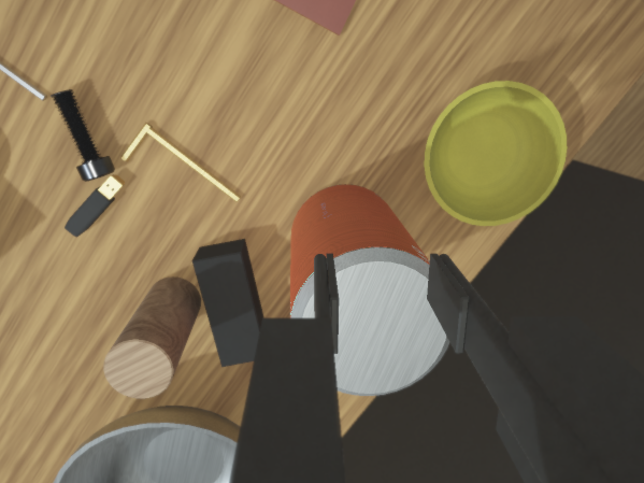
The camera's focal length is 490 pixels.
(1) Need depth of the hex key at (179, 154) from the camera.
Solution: 281 millimetres
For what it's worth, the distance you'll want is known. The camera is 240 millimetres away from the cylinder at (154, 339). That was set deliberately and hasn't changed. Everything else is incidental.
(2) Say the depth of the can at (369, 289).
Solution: 186 millimetres
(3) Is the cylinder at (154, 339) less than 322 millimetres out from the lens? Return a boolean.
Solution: true
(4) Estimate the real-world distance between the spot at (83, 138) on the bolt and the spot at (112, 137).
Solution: 18 millimetres
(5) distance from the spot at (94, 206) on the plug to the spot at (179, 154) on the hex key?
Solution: 57 millimetres
